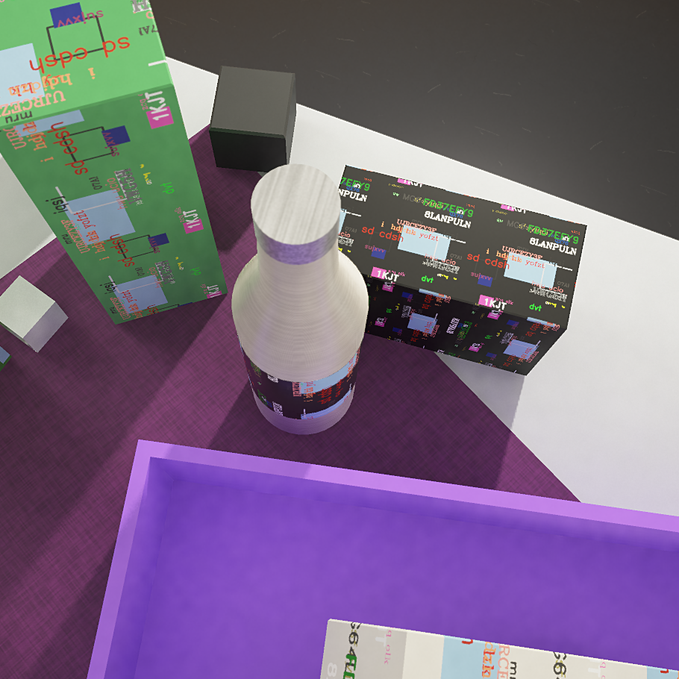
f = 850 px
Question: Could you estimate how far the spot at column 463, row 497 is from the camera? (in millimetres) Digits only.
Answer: 409

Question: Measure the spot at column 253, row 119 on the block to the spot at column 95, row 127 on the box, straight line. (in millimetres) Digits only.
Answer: 192

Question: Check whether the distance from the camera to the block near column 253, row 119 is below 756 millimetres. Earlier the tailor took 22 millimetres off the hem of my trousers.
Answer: Yes

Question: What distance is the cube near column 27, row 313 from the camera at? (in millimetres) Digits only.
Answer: 482

